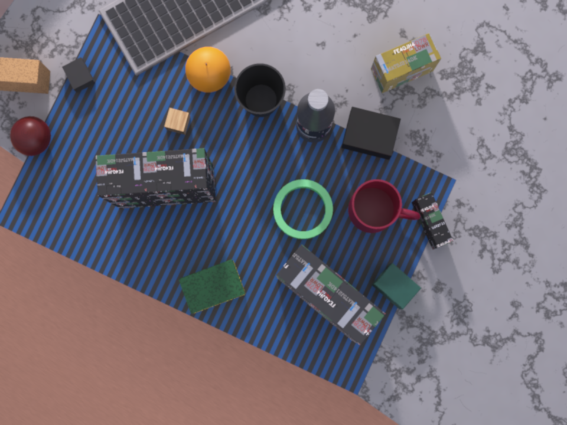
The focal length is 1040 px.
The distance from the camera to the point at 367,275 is 1.75m.
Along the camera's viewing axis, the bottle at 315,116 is 1.6m out.
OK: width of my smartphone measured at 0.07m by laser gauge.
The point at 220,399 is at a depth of 2.36m.
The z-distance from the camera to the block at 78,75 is 1.75m.
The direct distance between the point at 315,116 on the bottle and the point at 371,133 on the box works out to 0.16m.
